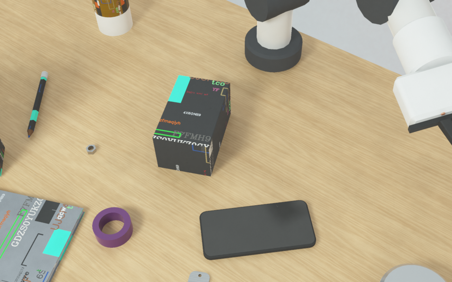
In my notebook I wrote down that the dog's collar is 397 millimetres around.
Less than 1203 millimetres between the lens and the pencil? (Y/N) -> Y
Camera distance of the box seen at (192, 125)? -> ~738 millimetres
